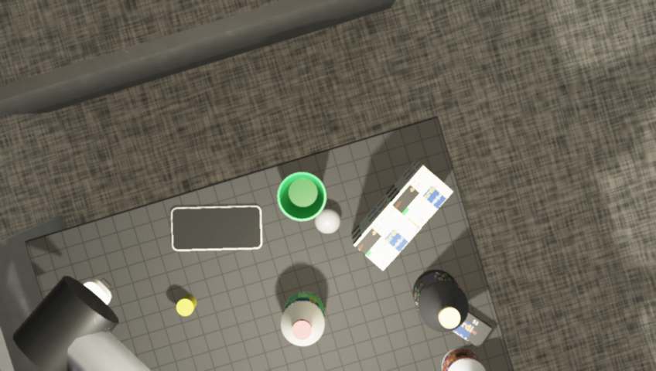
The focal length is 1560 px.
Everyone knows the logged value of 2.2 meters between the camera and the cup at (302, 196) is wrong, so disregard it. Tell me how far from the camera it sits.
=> The camera is separated from the cup at (302, 196) by 2.56 meters.
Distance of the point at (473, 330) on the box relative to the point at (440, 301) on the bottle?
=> Measured in 3D, the distance from the point at (440, 301) on the bottle to the point at (473, 330) on the box is 0.23 meters.
